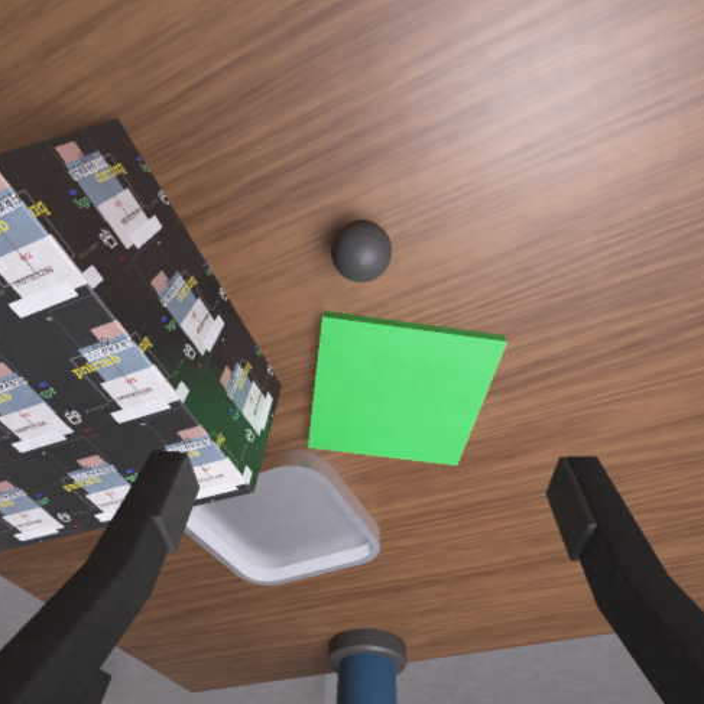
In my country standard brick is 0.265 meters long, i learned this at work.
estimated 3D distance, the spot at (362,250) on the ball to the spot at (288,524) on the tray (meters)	0.261
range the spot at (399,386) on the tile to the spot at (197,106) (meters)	0.183
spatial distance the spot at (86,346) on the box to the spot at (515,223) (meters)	0.203
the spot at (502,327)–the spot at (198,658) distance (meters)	0.559
